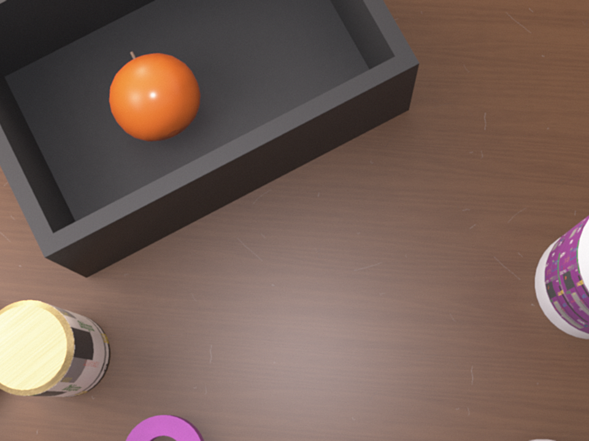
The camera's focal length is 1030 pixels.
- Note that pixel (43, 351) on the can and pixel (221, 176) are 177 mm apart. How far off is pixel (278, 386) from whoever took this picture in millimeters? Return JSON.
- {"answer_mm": 819}
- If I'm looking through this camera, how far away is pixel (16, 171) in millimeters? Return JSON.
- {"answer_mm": 736}
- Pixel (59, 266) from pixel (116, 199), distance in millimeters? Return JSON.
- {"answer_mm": 72}
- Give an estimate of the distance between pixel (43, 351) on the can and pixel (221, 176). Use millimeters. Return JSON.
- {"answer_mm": 177}
